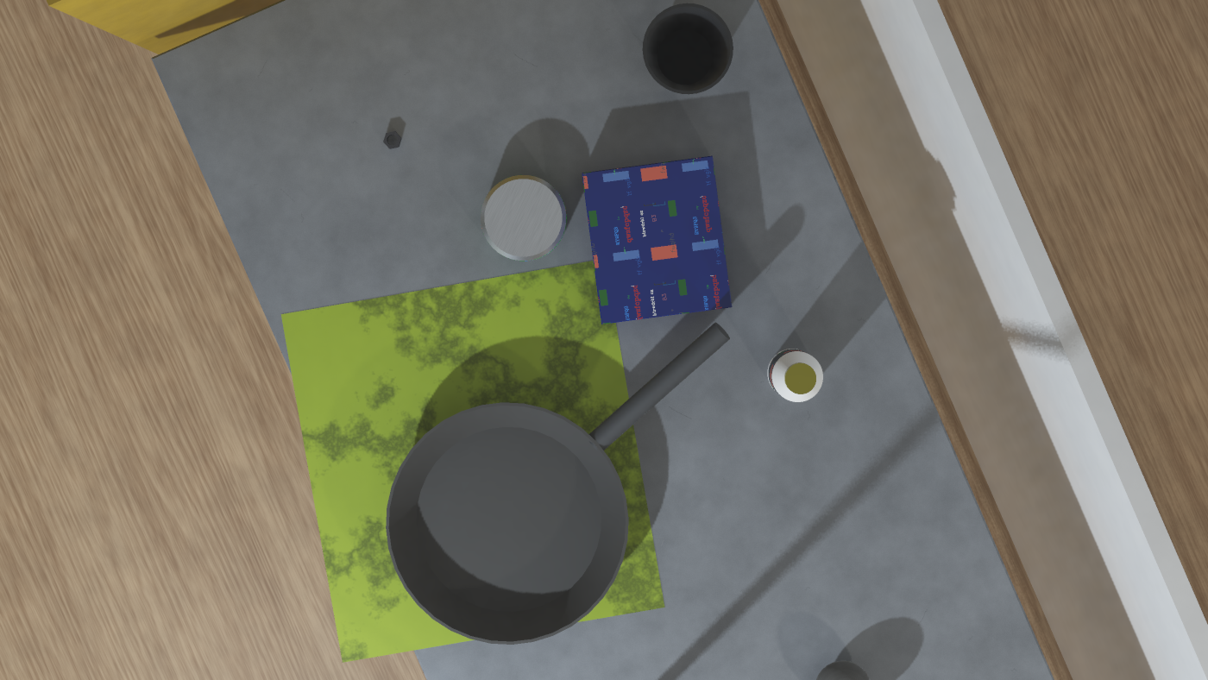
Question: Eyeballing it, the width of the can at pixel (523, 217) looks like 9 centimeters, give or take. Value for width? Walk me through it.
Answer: Depth ~ 250.9 cm
Edge pixels: (481, 217), (566, 217)
Size in the image = 566 - 481 = 85 px
Focal length ~ 2540 px
True size = depth * size in the image / focal length = 250.9 * 85 / 2540 = 8.4 cm
